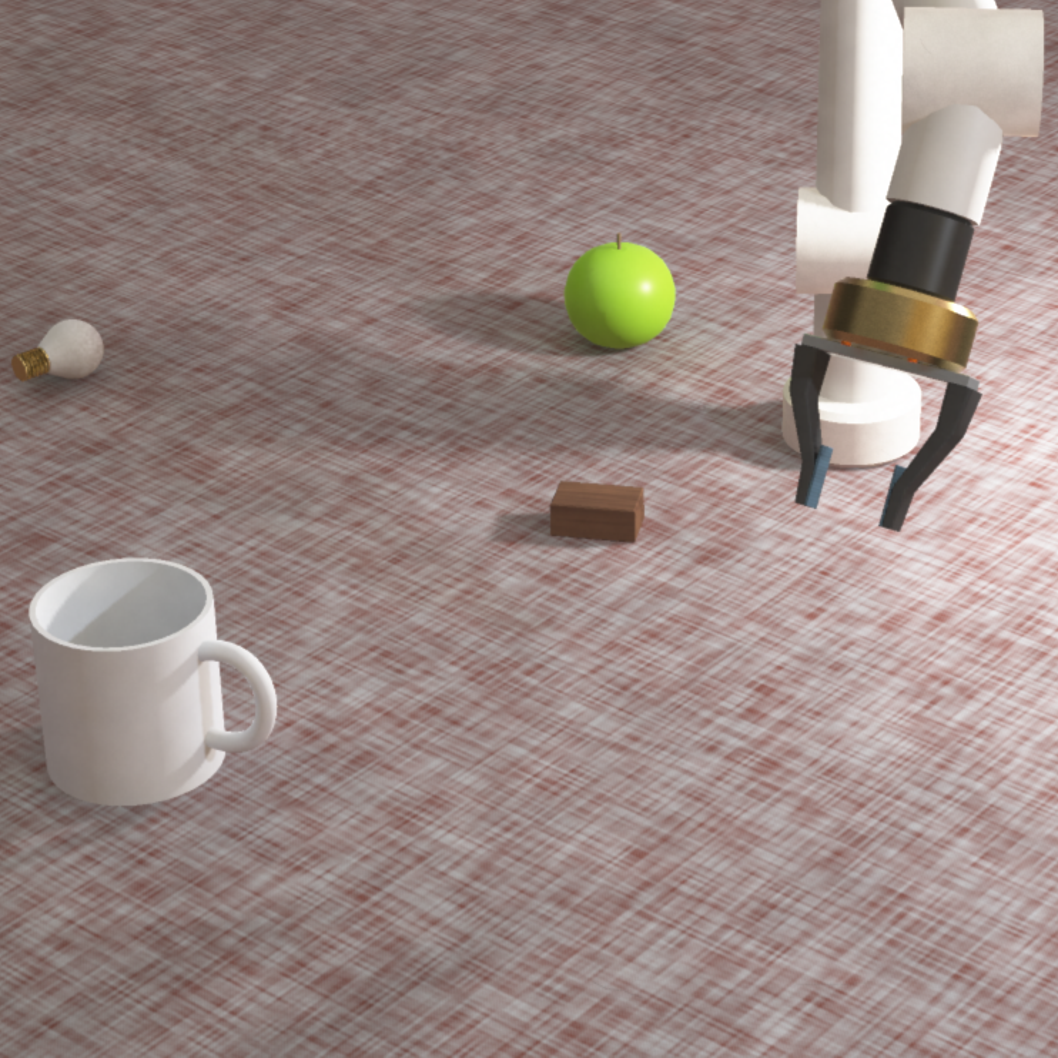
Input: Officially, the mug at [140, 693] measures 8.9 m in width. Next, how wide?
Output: Roughly 0.11 m. The 8.9 m figure must have the wrong number or unit.
